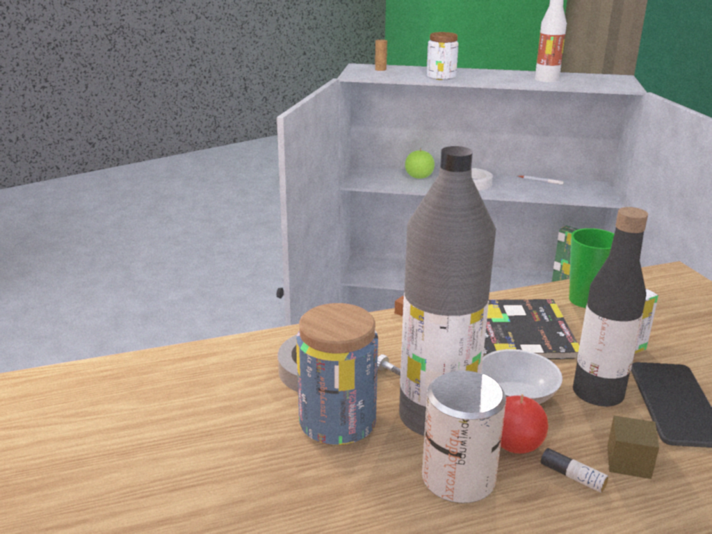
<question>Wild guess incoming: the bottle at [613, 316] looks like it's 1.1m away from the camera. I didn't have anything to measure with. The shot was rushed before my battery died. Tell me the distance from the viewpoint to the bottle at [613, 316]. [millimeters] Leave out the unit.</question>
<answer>807</answer>
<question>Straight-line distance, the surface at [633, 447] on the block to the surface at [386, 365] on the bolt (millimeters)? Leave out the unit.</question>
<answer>297</answer>
